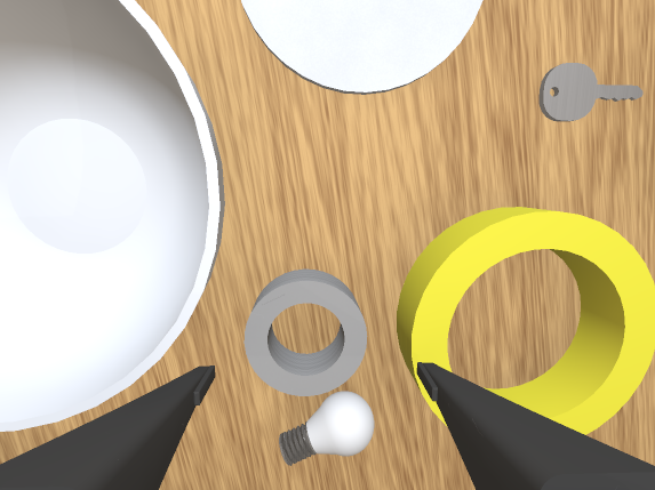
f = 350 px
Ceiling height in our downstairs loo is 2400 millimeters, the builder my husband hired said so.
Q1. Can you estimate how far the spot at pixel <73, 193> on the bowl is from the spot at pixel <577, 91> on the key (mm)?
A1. Approx. 218 millimeters

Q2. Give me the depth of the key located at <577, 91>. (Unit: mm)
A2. Approx. 150 millimeters

